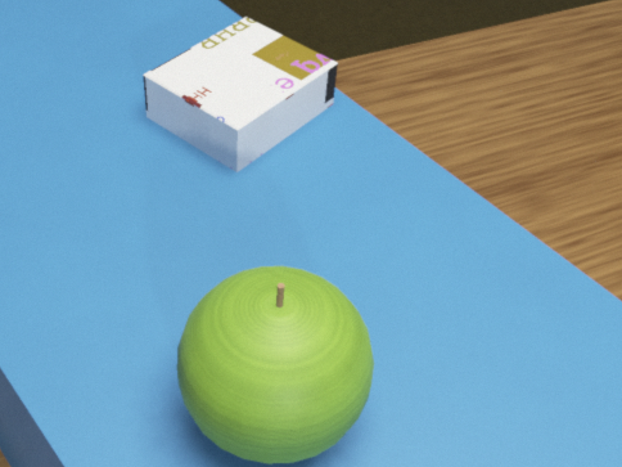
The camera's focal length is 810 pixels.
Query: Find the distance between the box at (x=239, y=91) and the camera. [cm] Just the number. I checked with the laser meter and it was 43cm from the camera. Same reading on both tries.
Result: 43
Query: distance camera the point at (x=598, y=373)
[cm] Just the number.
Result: 35.5
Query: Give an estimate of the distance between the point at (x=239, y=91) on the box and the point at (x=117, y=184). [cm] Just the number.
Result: 8.1
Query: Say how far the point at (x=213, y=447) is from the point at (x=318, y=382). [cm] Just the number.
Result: 6.8
